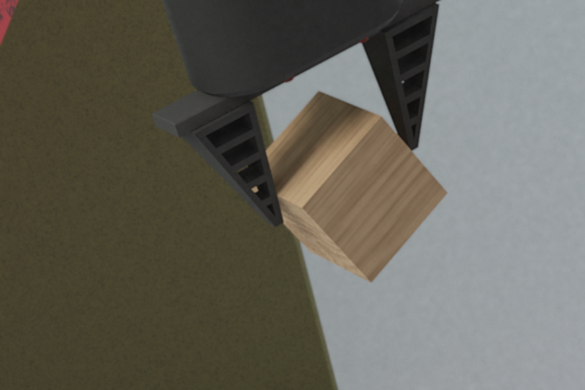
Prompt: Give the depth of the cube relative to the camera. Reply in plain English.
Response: Maybe 91.8 centimeters.

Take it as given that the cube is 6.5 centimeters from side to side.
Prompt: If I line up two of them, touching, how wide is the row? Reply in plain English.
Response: That would be 13 centimeters.

